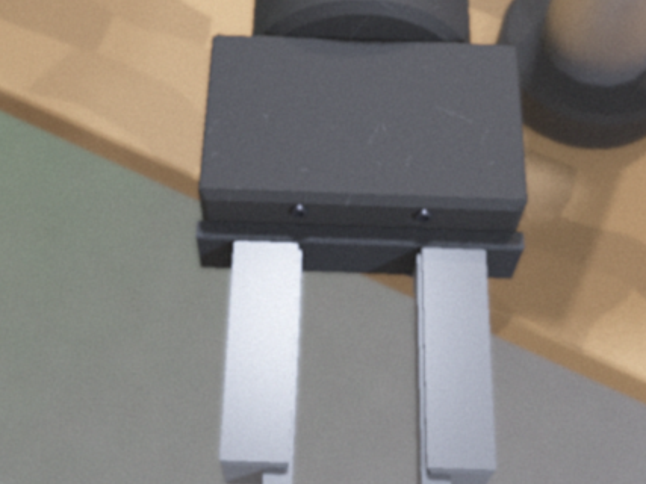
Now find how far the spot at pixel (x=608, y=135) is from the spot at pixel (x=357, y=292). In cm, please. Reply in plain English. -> It's about 67.8 centimeters.
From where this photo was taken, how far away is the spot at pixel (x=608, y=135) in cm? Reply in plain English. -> It's 63 centimeters away.
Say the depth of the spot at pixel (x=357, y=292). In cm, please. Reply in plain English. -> 128.6 centimeters from the camera.
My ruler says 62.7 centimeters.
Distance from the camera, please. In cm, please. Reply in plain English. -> The answer is 62.7 centimeters.
